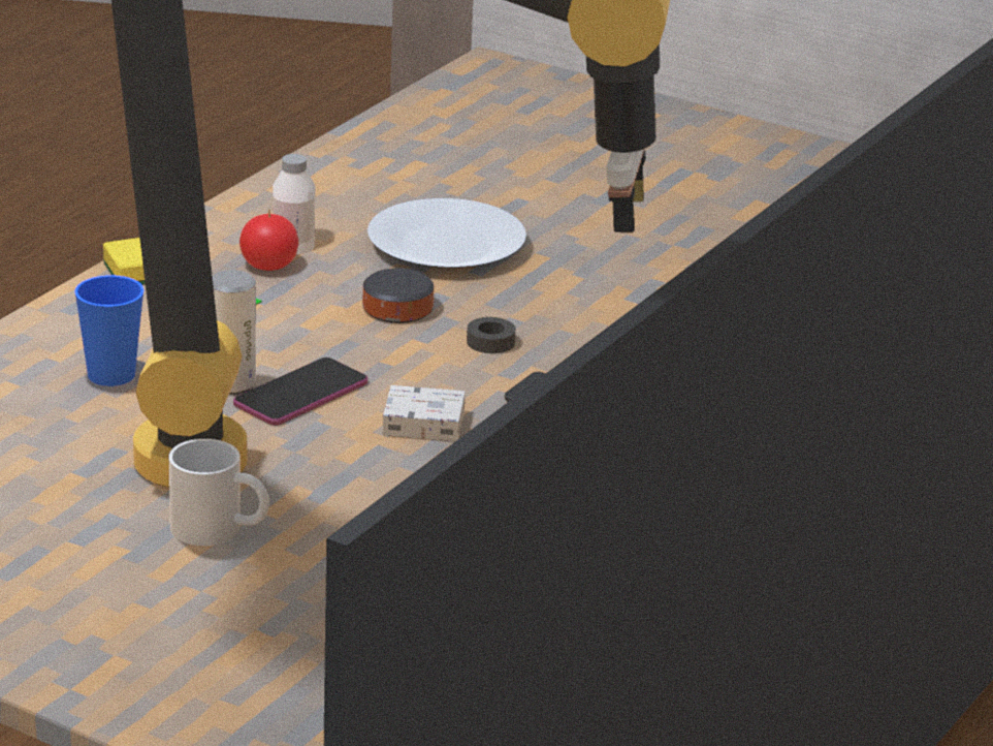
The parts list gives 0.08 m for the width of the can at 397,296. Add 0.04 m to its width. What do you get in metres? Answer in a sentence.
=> It works out to 0.12 m.
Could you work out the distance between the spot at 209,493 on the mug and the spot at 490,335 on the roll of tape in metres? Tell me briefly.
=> Straight line: 0.52 m.
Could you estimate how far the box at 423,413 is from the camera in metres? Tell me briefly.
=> Depth: 3.1 m.
